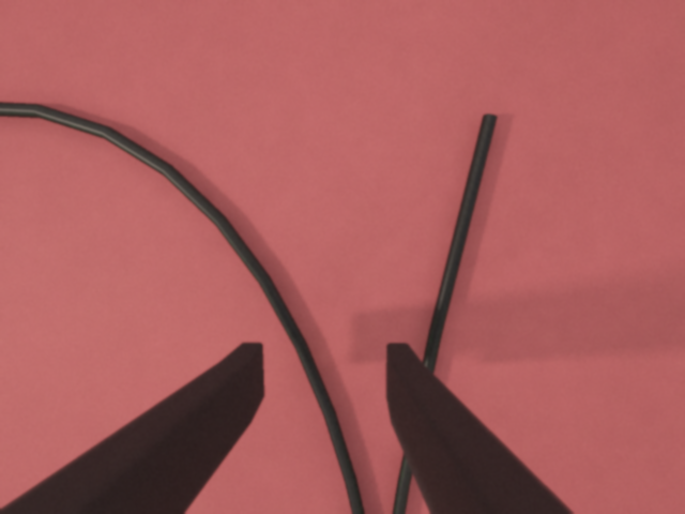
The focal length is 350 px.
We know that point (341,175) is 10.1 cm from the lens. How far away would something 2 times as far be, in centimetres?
20.2 cm

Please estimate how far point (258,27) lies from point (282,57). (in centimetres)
1.1 cm

